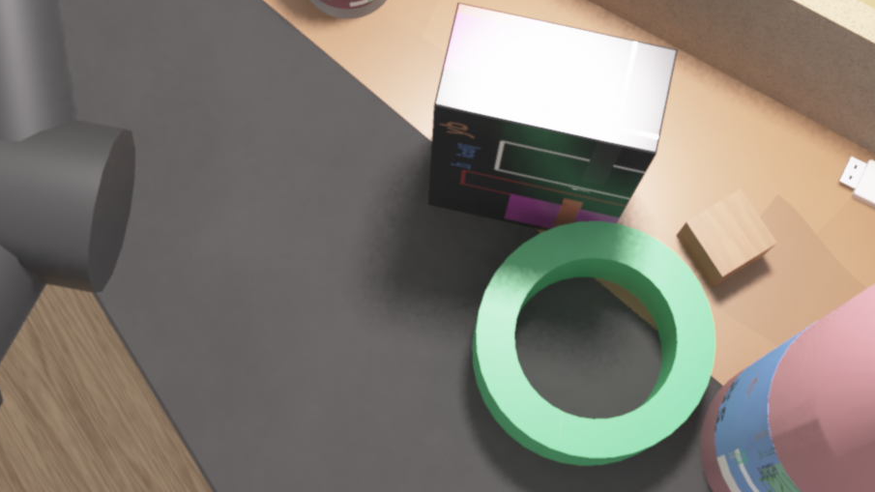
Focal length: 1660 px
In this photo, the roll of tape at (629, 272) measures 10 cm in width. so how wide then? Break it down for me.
Real span ≈ 10.0 cm (your figure)
Answer: 10.0 cm
